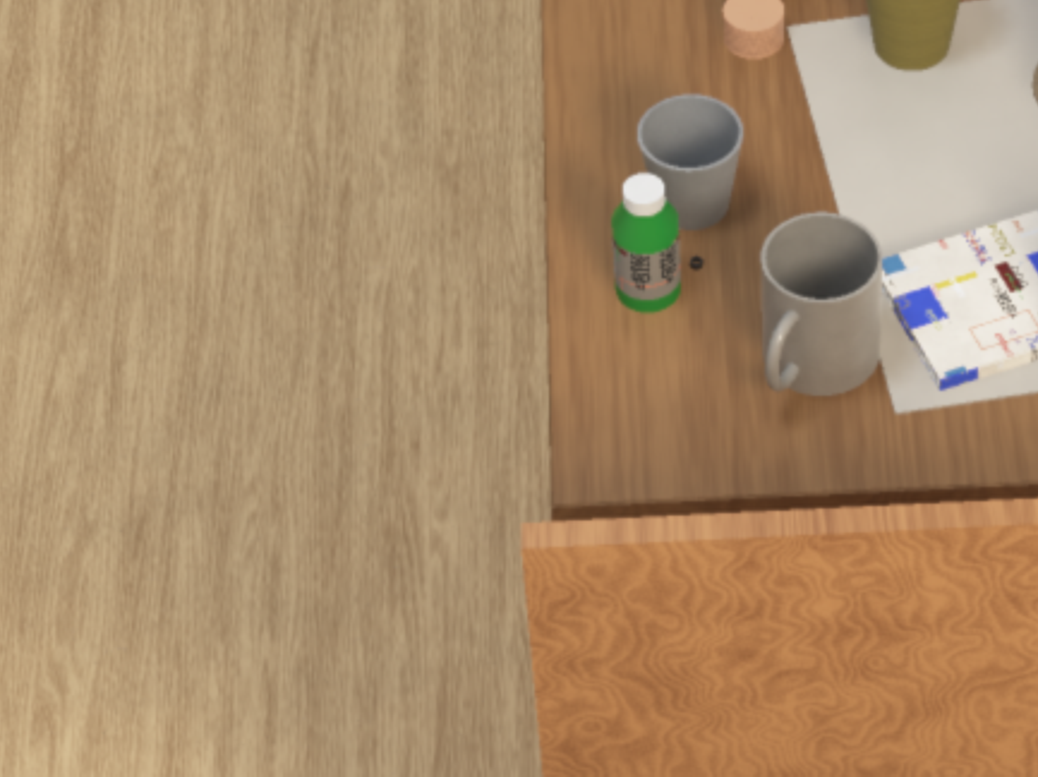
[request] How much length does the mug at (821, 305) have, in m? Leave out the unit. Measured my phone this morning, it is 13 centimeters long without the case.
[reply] 0.13
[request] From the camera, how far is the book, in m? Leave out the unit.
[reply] 2.62
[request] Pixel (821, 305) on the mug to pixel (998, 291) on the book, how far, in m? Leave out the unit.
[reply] 0.18
